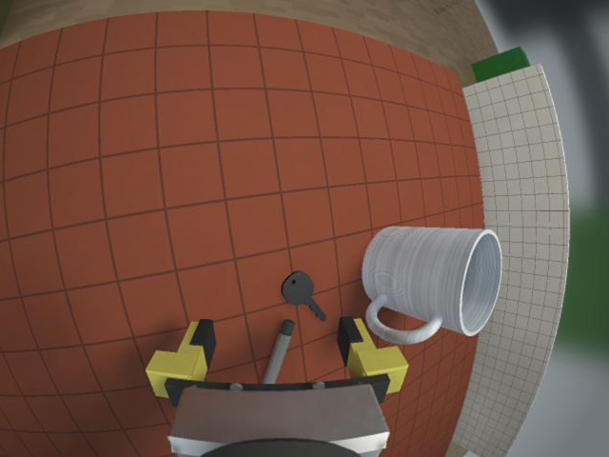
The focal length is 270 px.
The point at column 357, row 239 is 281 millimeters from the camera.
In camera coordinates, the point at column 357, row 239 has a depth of 281 millimeters.
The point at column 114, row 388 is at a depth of 166 millimeters.
